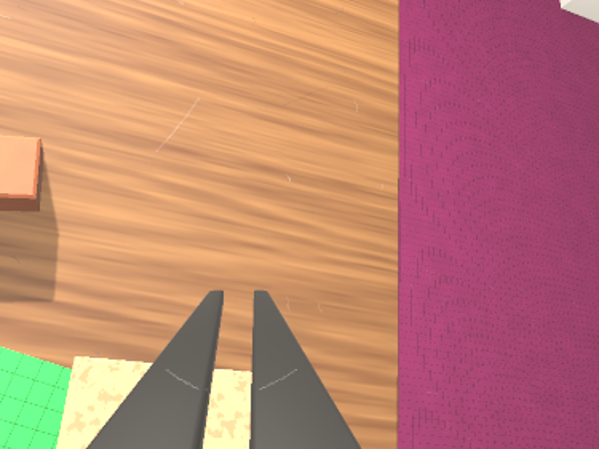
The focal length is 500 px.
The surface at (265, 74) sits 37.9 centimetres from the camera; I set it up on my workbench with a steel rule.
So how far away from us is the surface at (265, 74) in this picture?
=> 37.9 centimetres
